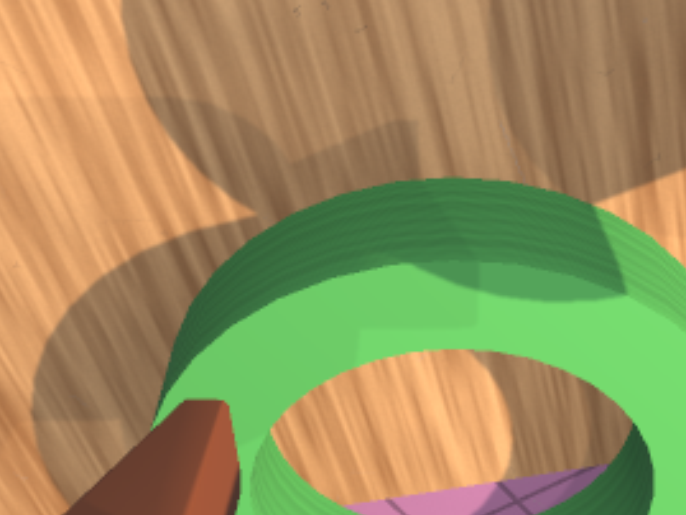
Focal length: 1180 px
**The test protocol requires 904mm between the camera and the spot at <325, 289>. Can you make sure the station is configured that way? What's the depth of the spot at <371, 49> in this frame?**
193mm

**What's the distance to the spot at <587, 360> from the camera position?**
199mm

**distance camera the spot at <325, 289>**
193mm

